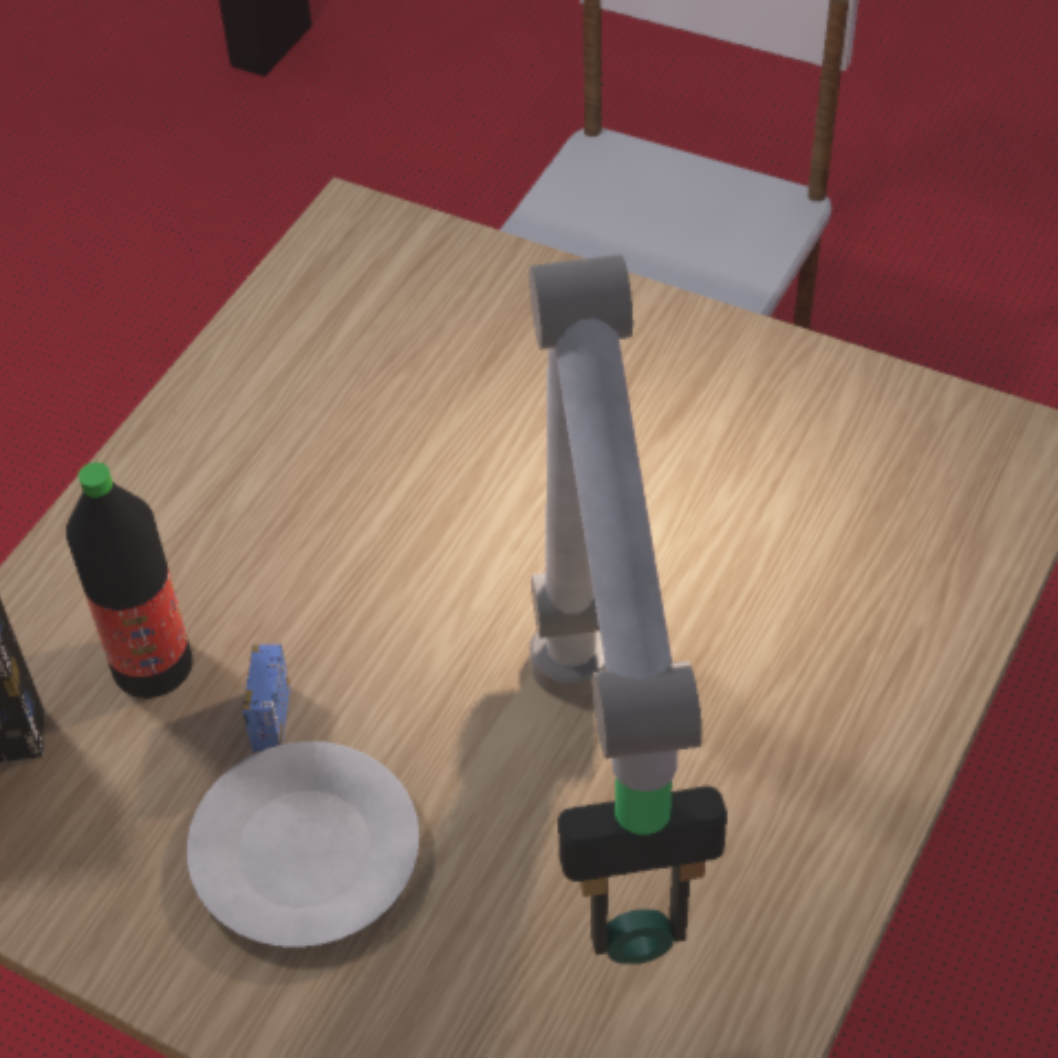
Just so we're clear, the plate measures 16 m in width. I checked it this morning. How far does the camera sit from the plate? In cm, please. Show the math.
16 m can't be right, so I'll go by the picture.
Real size: about 22.6 cm
Edges: (188, 844), (417, 844)
Size in pixels = 417 - 188 = 229 px
Focal length: about 1920 px
Distance from the camera = focal length * real size / size in pixels = 1920 * 22.6 / 229 = 189.5 cm
